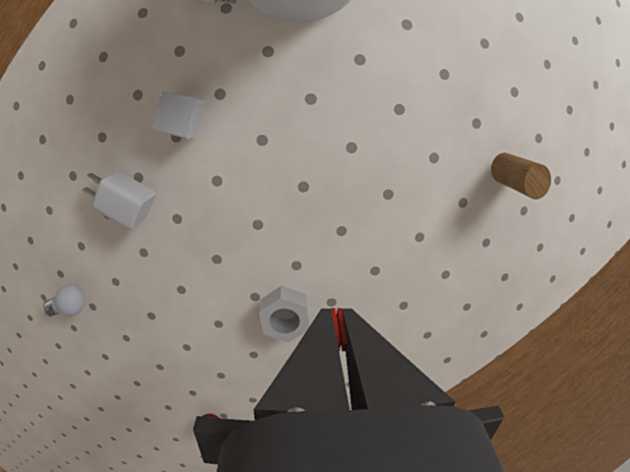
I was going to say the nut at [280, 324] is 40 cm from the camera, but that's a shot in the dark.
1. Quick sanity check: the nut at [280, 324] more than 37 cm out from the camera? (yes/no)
no
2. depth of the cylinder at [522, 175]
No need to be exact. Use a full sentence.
In camera coordinates, the cylinder at [522, 175] has a depth of 22 cm.
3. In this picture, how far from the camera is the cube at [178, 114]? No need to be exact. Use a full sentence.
The cube at [178, 114] sits 21 cm from the camera.
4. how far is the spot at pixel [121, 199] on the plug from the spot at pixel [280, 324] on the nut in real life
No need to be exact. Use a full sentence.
Measured in 3D, the distance from the spot at pixel [280, 324] on the nut to the spot at pixel [121, 199] on the plug is 16 cm.
